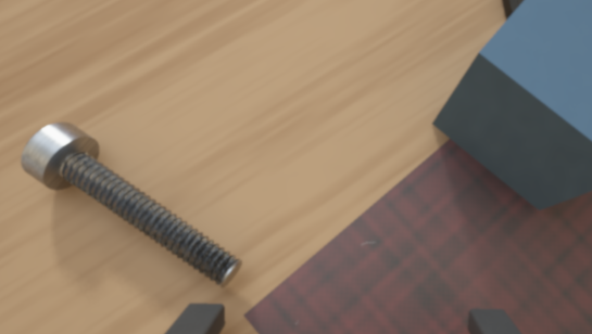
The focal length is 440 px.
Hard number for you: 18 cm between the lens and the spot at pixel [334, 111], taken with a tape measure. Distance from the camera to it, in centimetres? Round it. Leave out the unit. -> 18
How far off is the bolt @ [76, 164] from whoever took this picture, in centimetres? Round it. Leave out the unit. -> 16
